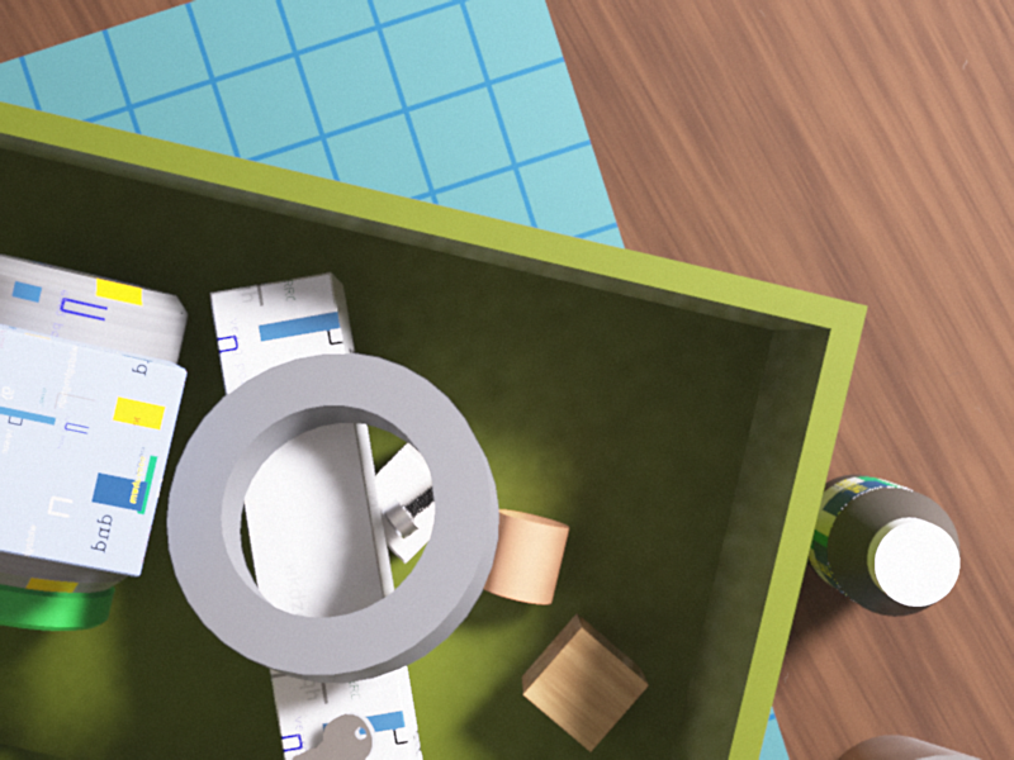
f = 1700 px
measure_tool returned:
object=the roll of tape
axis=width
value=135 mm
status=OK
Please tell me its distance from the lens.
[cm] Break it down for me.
Physical span = 13.5 cm (given)
Edge pixels: (188, 443), (480, 589)
Apparent span = √((480 − 188)² + (589 − 443)²) = 326 px
Depth = focal length × physical span / apparent span = 1700 × 13.5 / 326 = 70.4 cm
